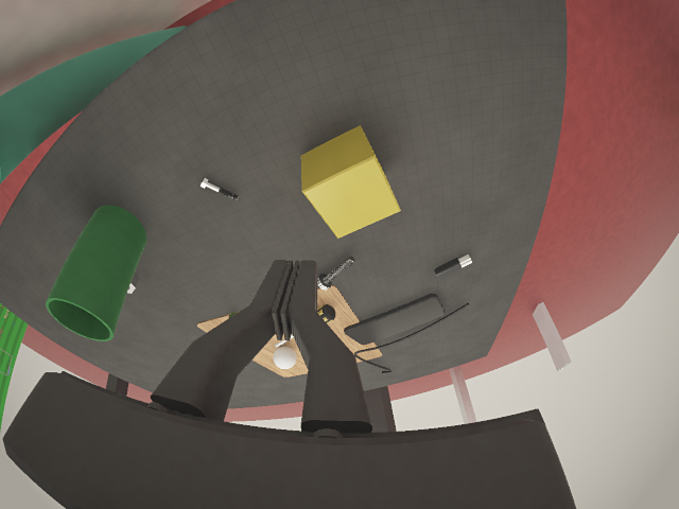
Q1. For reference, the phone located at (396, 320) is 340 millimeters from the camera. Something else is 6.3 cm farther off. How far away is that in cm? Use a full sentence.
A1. That would be 40.3 cm.

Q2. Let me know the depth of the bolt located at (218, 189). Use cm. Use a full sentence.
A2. The distance from the camera to the bolt located at (218, 189) is 17.7 cm.

